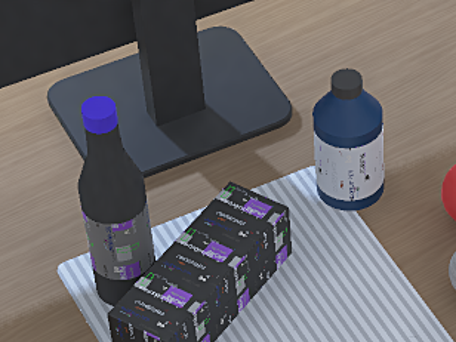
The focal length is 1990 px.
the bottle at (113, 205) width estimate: 0.06 metres
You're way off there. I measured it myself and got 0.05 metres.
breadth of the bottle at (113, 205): 0.05 metres
